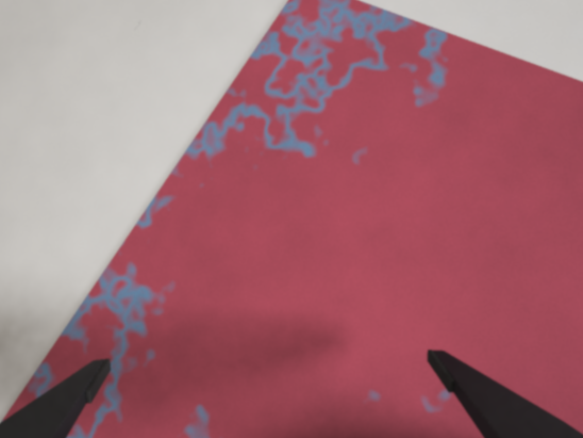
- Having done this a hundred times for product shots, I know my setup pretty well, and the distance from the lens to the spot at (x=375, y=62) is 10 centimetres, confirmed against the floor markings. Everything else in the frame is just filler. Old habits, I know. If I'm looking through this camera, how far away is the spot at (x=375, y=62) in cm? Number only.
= 10
